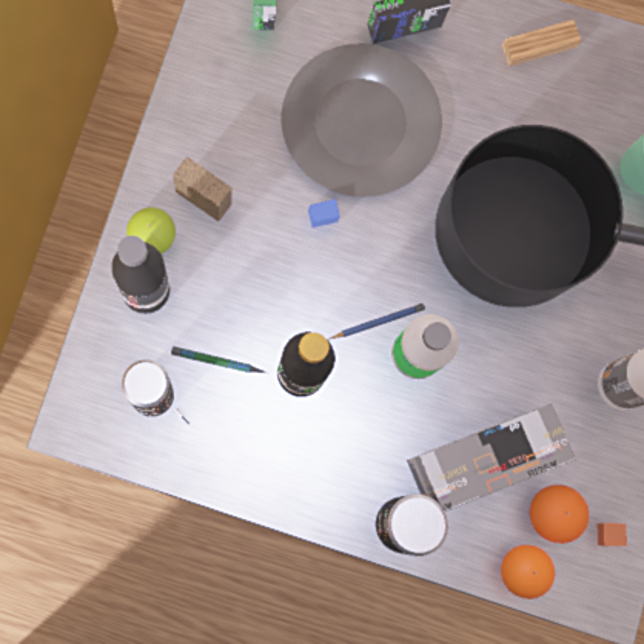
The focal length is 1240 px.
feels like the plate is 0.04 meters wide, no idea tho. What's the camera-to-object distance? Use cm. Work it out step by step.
Physical size ≈ 19.9 cm
Edges: (282, 120), (441, 120)
Apparent size = 441 - 282 = 159 px
Distance = focal length × physical size / apparent size = 1240 × 19.9 / 159 = 155.2 cm
